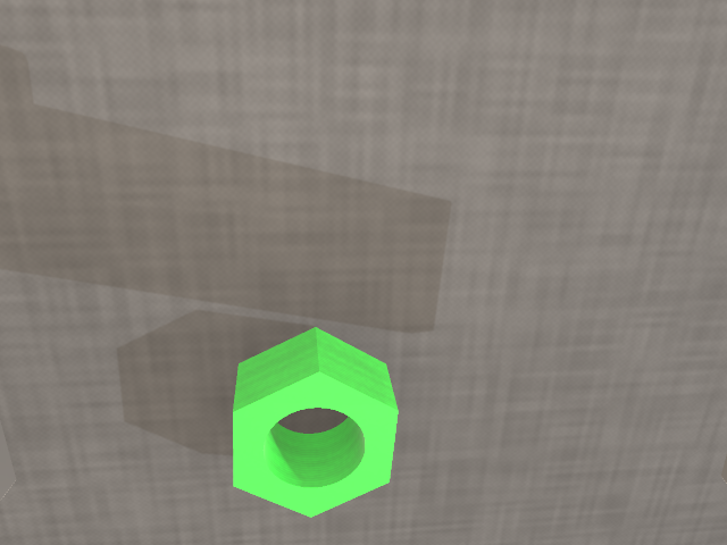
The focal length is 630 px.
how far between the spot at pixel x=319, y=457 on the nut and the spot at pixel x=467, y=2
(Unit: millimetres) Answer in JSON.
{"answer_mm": 77}

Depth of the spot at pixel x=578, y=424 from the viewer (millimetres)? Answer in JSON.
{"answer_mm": 122}

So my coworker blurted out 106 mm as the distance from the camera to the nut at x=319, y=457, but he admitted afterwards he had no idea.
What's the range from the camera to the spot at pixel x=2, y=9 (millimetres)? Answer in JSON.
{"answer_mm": 81}

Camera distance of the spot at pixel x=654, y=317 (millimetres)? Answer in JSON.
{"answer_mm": 114}

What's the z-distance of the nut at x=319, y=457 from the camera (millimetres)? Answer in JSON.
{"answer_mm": 110}

